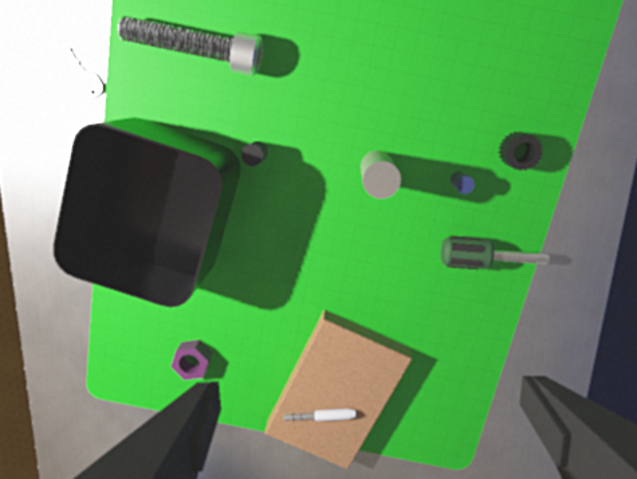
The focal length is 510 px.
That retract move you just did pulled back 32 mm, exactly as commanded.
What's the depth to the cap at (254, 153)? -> ~408 mm.
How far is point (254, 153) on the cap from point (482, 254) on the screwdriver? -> ~206 mm.
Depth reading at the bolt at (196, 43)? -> ~390 mm.
